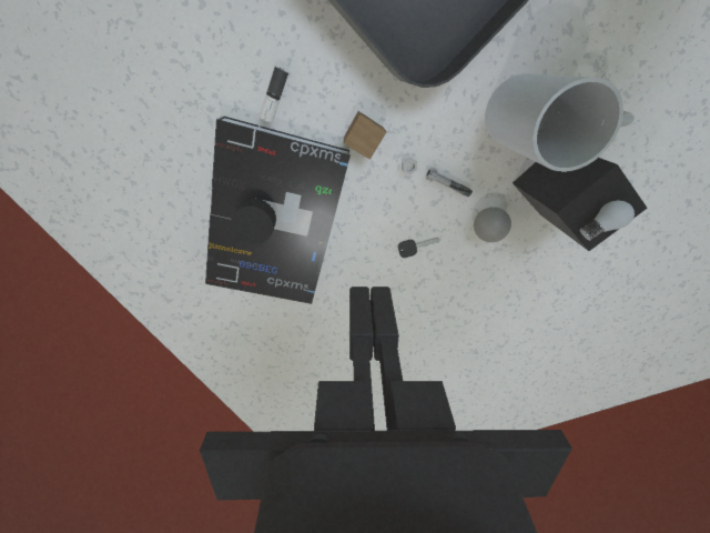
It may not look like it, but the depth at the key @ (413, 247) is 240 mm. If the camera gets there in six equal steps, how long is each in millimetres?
It works out to 40 mm.
